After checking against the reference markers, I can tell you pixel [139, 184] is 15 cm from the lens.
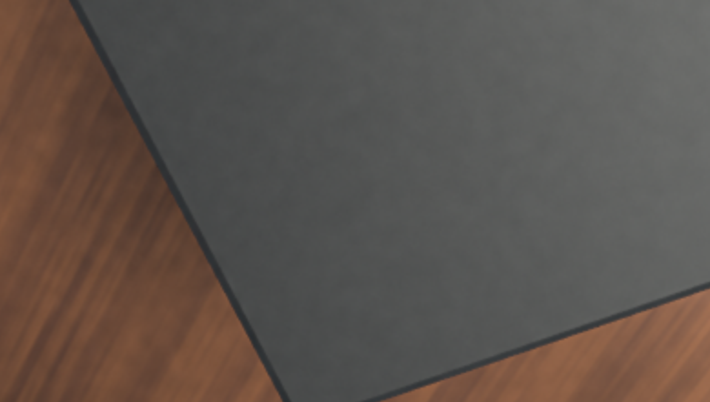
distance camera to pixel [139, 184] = 15 cm
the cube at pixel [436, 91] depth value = 9.5 cm
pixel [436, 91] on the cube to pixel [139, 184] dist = 6.3 cm
